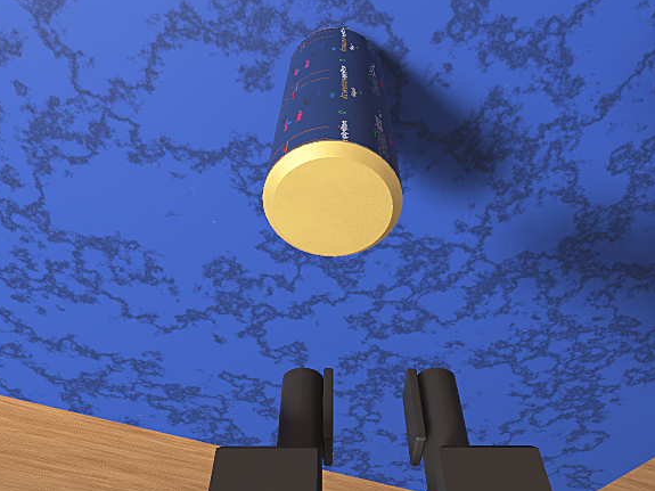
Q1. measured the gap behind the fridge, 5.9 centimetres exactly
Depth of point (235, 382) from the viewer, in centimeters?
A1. 48.6 cm

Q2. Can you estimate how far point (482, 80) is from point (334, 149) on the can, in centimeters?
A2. 15.9 cm

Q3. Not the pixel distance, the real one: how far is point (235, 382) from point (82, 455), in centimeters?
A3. 177.4 cm

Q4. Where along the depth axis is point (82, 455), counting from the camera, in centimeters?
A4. 191.8 cm

